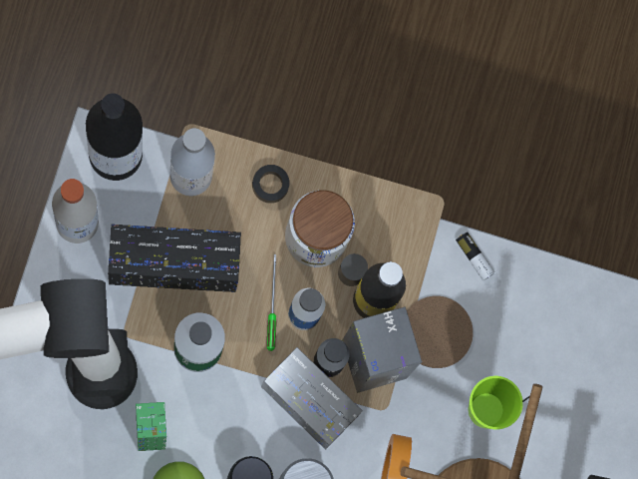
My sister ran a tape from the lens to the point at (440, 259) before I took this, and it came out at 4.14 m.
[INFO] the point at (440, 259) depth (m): 4.14
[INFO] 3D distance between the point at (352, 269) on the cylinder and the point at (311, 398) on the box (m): 0.24
